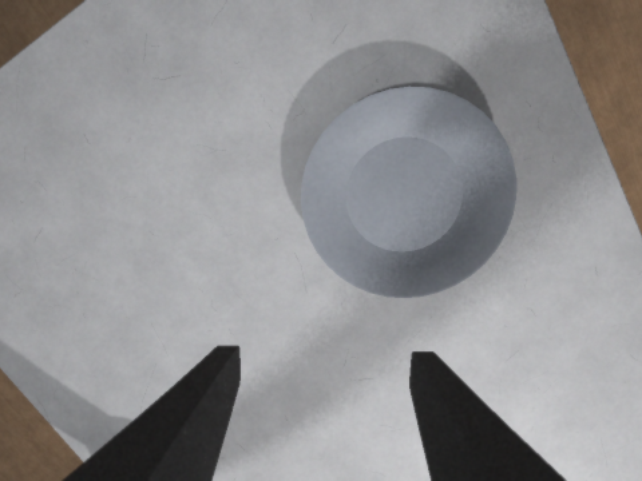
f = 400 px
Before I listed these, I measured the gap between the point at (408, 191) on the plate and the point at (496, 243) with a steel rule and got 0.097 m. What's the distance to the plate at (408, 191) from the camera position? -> That's 0.39 m.
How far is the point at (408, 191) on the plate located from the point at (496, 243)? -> It's 0.097 m.
